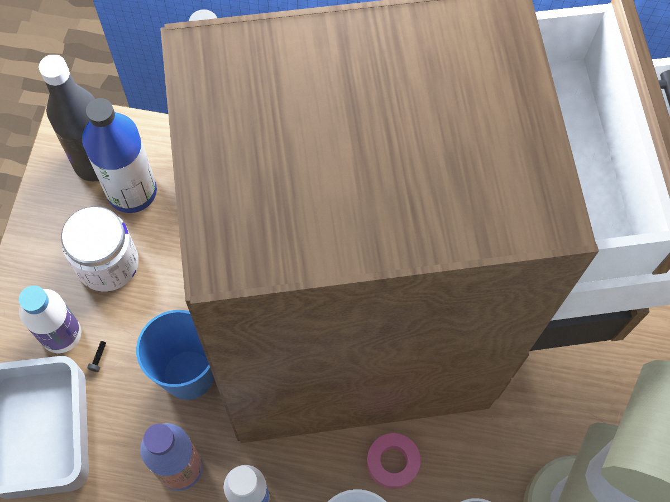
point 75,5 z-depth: 254.7 cm
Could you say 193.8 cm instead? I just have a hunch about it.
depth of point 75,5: 254.7 cm
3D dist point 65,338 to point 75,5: 158.2 cm
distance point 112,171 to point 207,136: 44.9 cm
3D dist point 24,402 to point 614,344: 72.7 cm
